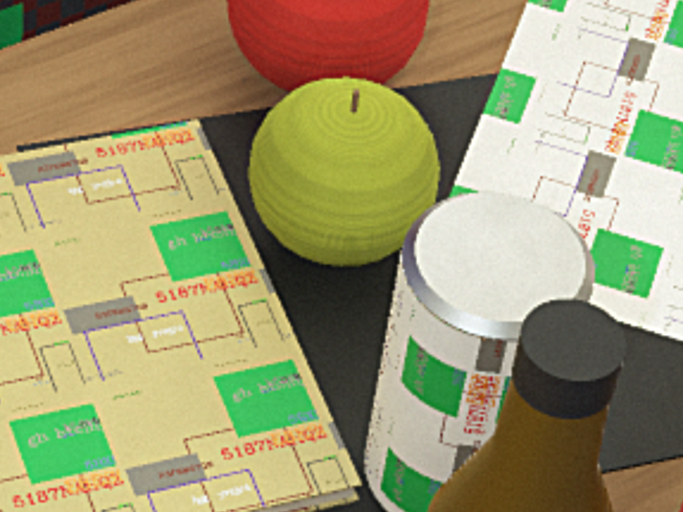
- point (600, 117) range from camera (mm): 1175
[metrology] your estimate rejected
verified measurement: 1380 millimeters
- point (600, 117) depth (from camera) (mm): 1380
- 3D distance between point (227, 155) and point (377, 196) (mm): 117
